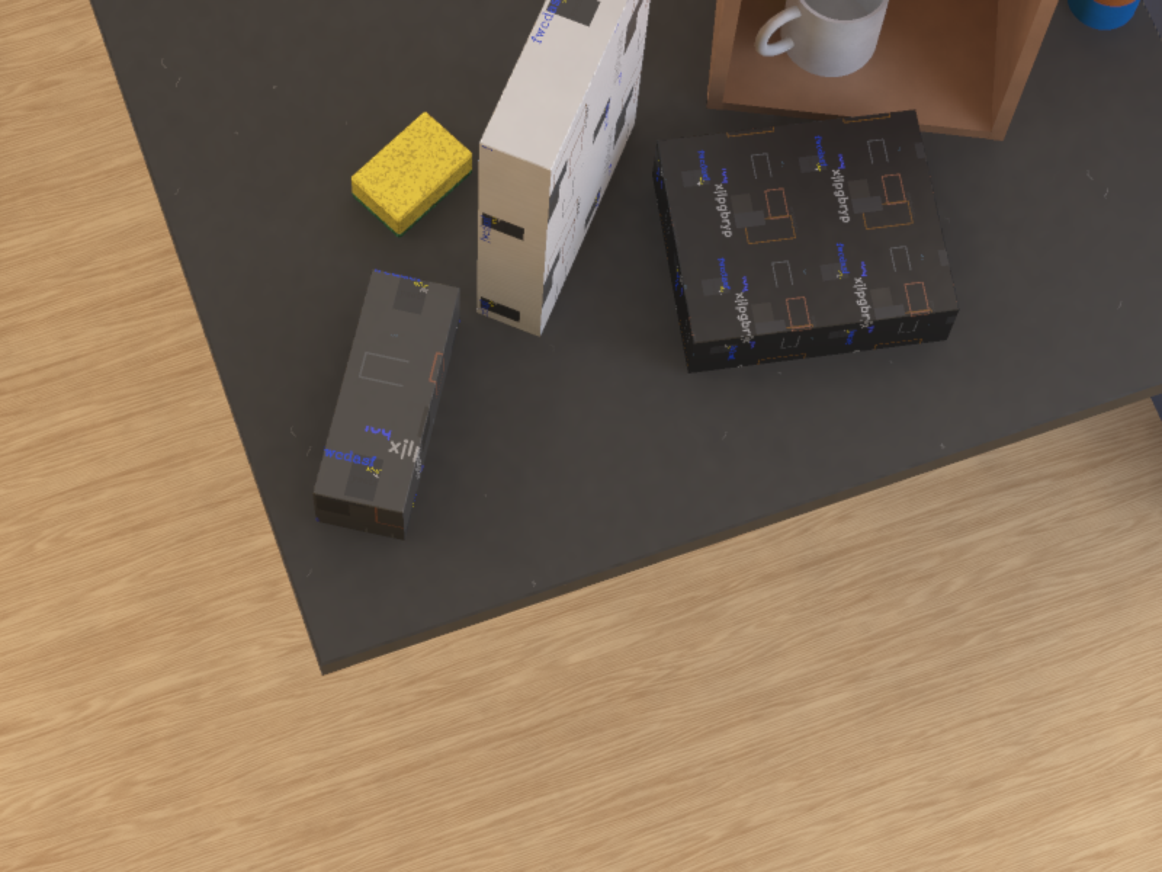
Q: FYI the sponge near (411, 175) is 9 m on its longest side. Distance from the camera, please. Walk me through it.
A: 9 m can't be right, so I'll go by the picture.
Actual span: about 9.2 cm
Edge pixels: (371, 211), (454, 136)
Span in pixels = sqrt((454 - 371)^2 + (211 - 136)^2) = 112 px
Focal length: about 2850 px
Distance from the camera = focal length * actual span / span in pixels = 2850 * 9.2 / 112 = 234.1 cm
